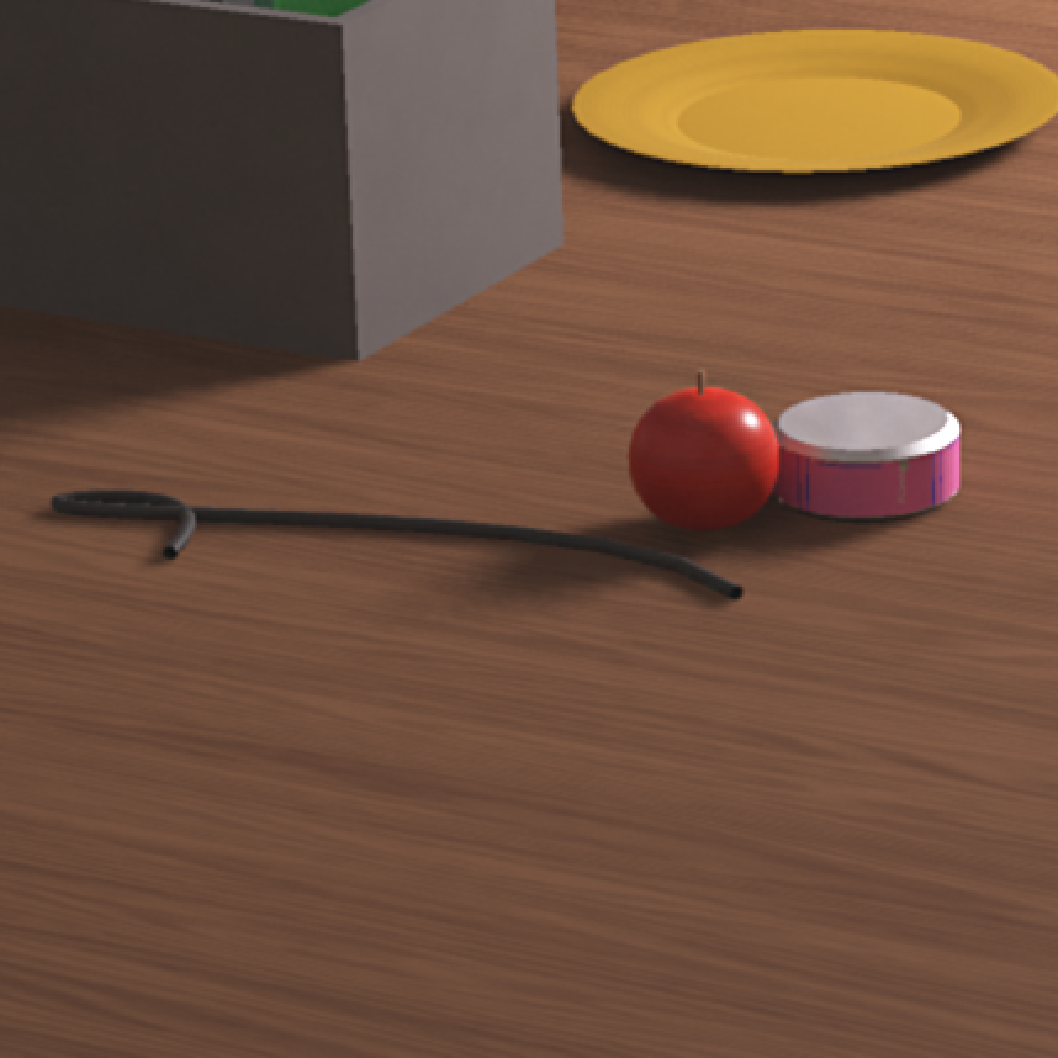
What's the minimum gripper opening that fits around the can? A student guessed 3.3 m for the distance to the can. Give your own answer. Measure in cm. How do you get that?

Depth ≈ 269.7 cm
Edge pixels: (780, 457), (958, 457)
Size in the image = 958 - 780 = 178 px
Focal length ≈ 6040 px
Real size = depth * size in the image / focal length = 269.7 * 178 / 6040 = 7.9 cm
